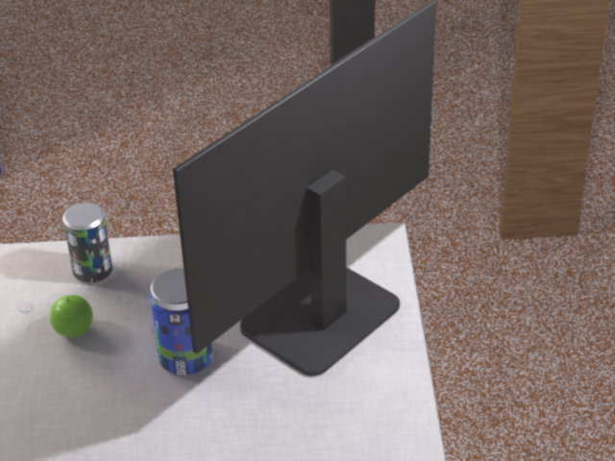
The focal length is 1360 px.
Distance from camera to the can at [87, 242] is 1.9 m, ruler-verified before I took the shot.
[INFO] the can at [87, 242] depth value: 1.9 m.
